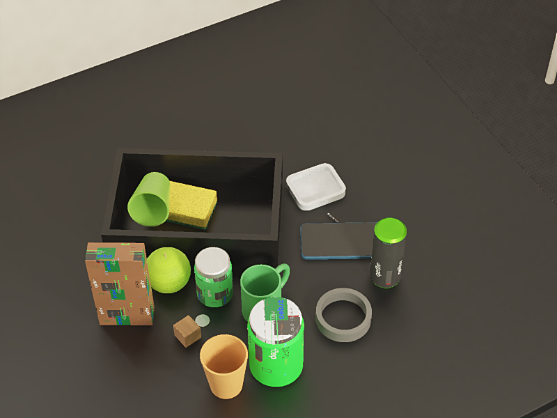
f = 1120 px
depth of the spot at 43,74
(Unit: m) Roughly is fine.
2.2m.
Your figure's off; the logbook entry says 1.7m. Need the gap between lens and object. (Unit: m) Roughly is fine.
1.7m.
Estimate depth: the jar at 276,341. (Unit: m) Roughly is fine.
1.3m.
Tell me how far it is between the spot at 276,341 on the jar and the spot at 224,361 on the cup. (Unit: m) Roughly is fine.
0.1m.
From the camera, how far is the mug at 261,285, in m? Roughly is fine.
1.4m.
